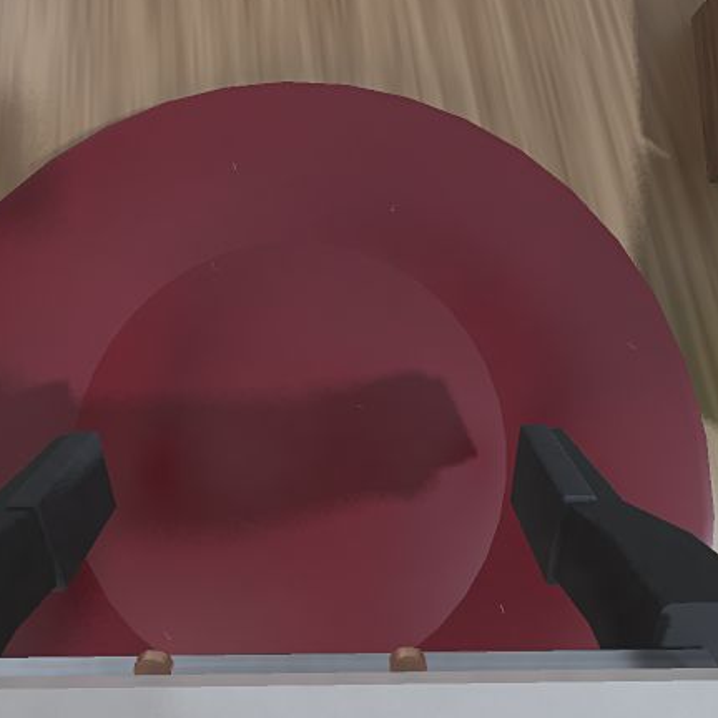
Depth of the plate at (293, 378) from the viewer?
About 14.4 cm.
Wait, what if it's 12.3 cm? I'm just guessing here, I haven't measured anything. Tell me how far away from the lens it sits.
Approximately 14.4 cm.
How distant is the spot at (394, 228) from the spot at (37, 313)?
11 cm
